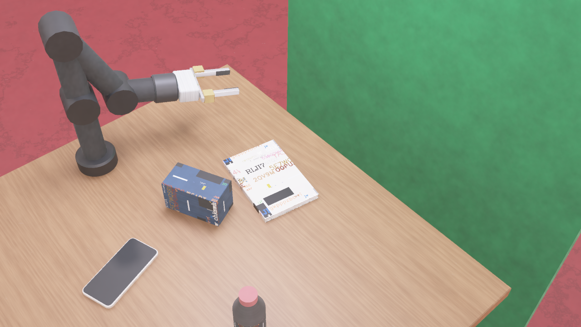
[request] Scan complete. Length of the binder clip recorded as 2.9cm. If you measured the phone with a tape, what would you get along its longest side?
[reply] ~14cm
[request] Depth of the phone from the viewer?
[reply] ~115.1cm
